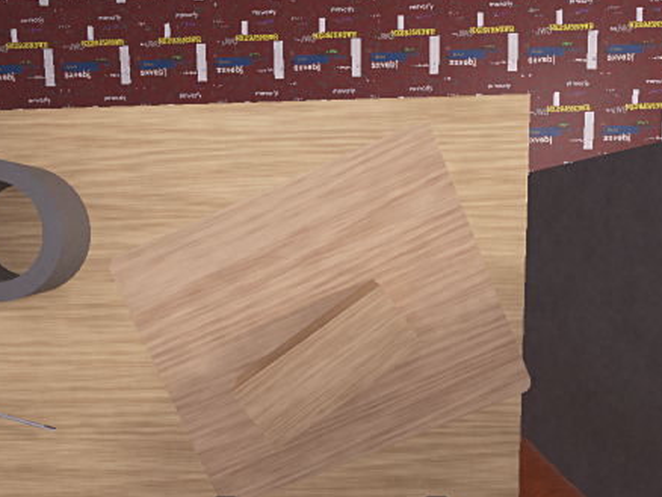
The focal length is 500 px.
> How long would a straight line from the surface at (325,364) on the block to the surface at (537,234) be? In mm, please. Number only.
934
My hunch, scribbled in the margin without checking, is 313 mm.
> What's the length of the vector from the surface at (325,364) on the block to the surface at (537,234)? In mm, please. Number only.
934
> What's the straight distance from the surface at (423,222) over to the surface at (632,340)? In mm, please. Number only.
611
